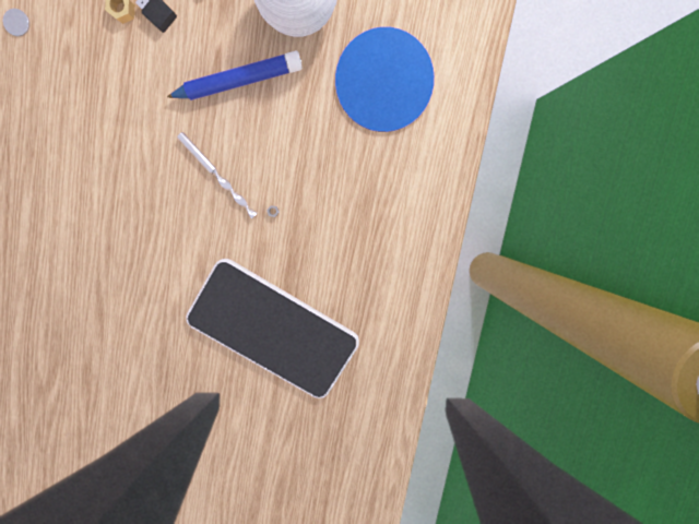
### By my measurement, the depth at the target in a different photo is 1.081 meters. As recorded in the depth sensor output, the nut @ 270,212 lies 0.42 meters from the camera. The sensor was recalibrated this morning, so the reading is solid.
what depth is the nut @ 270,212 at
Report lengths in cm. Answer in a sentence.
The distance between the lens and the nut @ 270,212 is 42 centimetres.

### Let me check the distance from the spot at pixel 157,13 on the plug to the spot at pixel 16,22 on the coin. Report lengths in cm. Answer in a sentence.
The Euclidean distance from the spot at pixel 157,13 on the plug to the spot at pixel 16,22 on the coin measures 14.4 centimetres.

